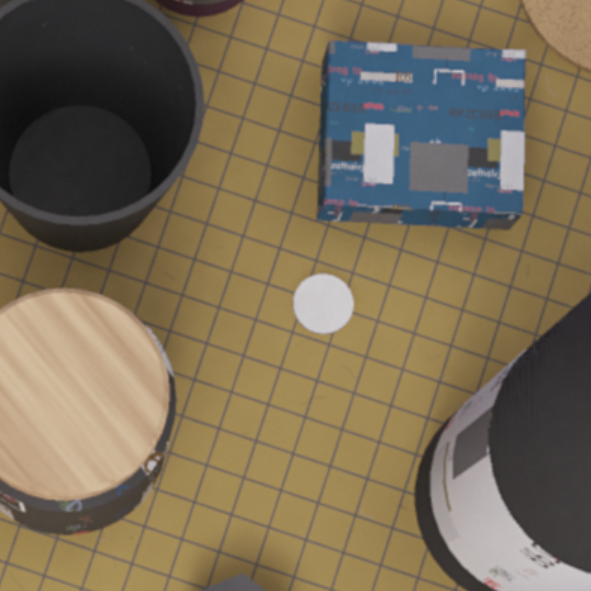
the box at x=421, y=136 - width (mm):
82
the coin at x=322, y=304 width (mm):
24
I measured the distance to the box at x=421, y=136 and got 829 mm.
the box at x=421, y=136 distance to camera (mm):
829
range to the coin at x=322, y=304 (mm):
844
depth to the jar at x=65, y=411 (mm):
720
